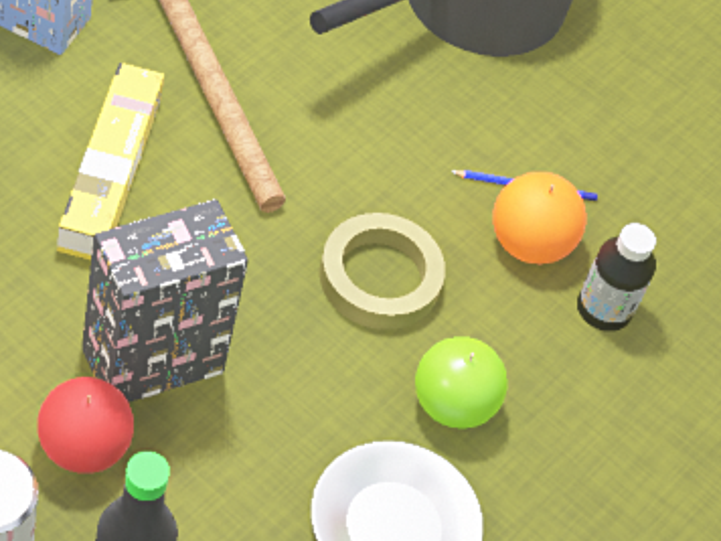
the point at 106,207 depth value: 1.79 meters
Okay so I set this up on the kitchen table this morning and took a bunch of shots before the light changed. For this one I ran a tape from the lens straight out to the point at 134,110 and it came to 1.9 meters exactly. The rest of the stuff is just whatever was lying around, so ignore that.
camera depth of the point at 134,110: 1.9 meters
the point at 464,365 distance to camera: 1.76 meters
